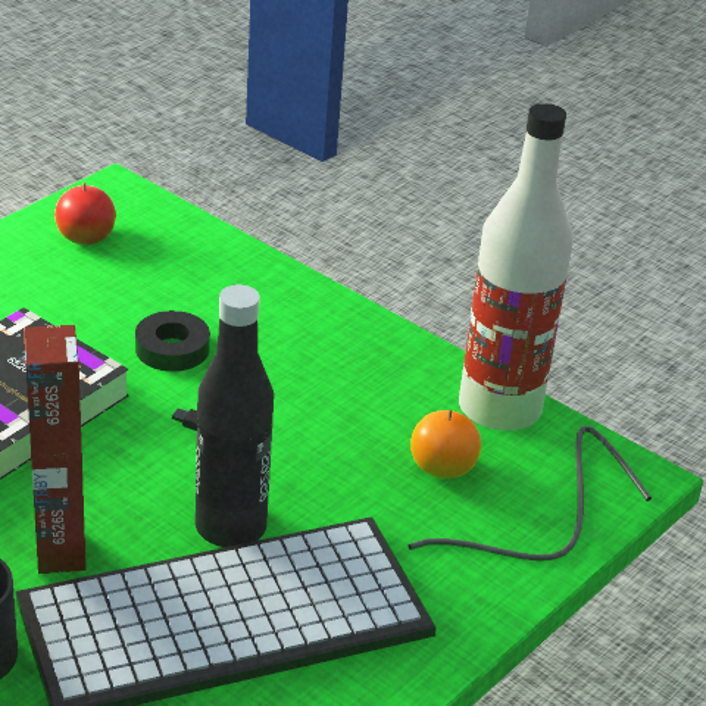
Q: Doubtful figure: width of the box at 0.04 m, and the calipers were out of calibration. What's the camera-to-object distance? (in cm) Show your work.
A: Physical size ≈ 3.8 cm
Edges: (32, 450), (81, 447)
Size in the image = √((81 - 32)² + (450 - 447)²) = 49 px
Focal length ≈ 1660 px
Depth = focal length × physical size / size in the image = 1660 × 3.8 / 49 = 128.7 cm
